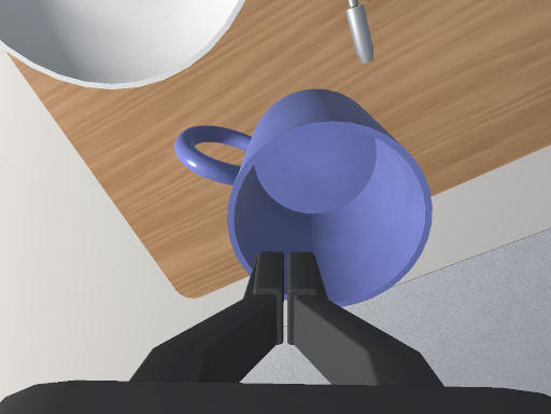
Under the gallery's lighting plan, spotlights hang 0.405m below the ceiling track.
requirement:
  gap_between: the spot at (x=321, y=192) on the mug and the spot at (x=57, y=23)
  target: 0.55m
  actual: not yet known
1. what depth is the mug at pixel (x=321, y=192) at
0.287m
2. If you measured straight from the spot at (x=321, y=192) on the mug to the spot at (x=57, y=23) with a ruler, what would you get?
0.195m
